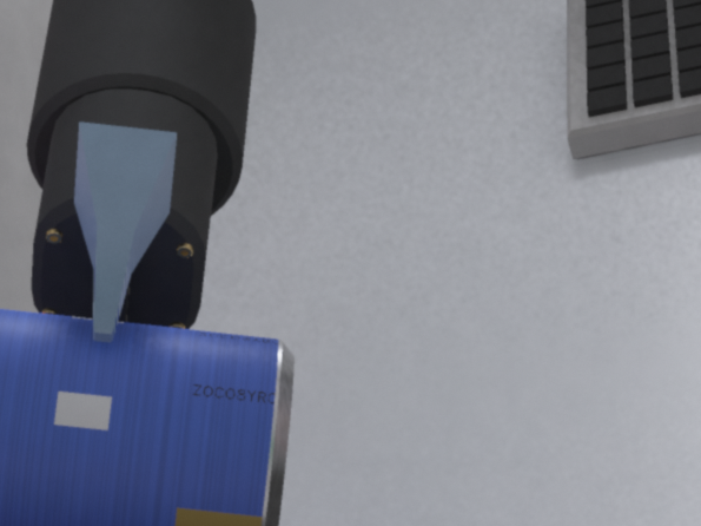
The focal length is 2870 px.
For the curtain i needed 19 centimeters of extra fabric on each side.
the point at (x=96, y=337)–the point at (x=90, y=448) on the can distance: 3.4 centimeters.
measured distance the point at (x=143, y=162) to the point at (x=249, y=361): 6.6 centimeters.
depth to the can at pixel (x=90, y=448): 79.4 centimeters.
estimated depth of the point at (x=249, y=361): 81.3 centimeters.
